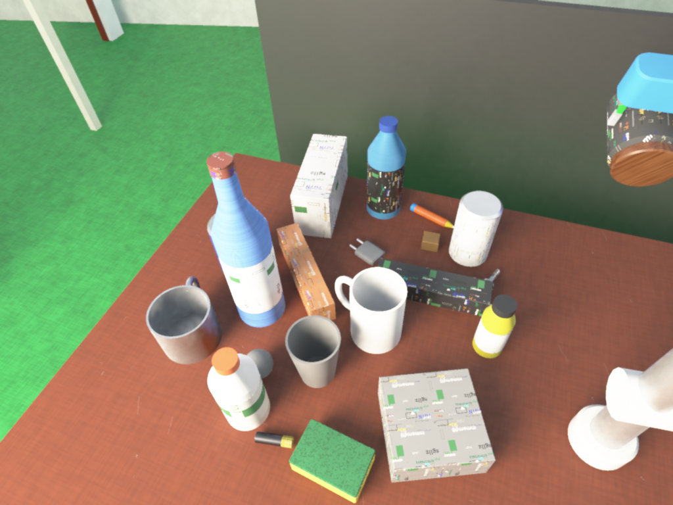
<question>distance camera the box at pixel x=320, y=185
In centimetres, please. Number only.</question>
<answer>78.6</answer>
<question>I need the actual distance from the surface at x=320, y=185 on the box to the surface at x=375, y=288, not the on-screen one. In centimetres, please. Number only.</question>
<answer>21.8</answer>
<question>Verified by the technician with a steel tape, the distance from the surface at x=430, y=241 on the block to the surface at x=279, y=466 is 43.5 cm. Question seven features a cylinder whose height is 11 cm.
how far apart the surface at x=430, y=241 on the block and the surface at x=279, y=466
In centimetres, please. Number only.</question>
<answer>43.5</answer>
